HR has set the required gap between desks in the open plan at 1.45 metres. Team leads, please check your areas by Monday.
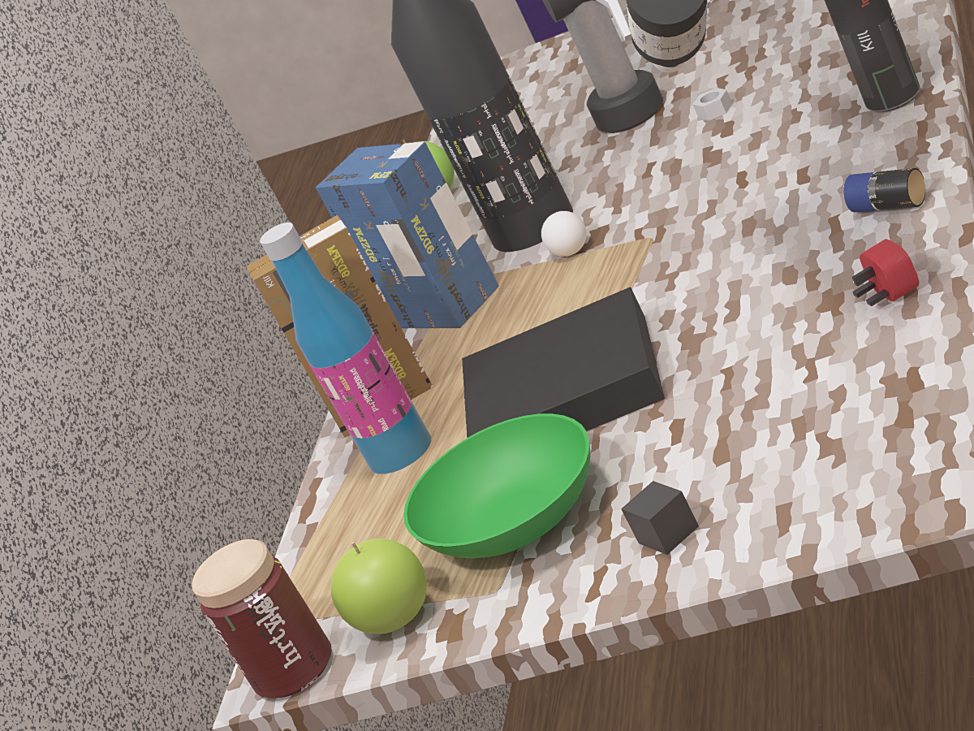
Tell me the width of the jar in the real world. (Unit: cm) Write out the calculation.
Distance ≈ 146.5 cm
Endpoints: (224, 643), (299, 594)
Size in pixels = sqrt((299 - 224)^2 + (643 - 594)^2) = 90 px
Focal length ≈ 1990 px
Actual size = distance * size in pixels / focal length = 146.5 * 90 / 1990 = 6.6 cm
